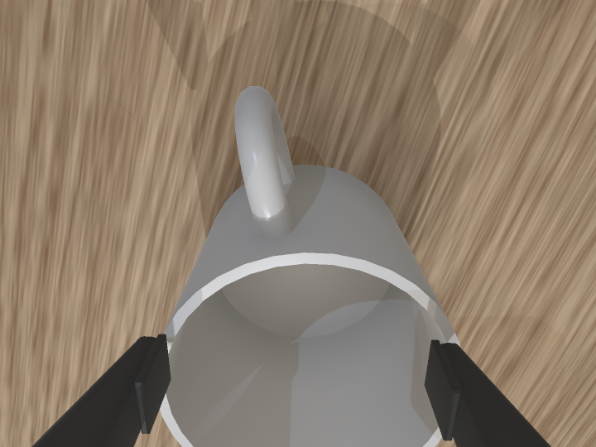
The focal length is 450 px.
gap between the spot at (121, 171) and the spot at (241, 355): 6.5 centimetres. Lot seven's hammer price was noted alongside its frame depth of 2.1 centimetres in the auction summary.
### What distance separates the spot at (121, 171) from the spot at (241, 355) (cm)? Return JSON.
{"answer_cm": 6.5}

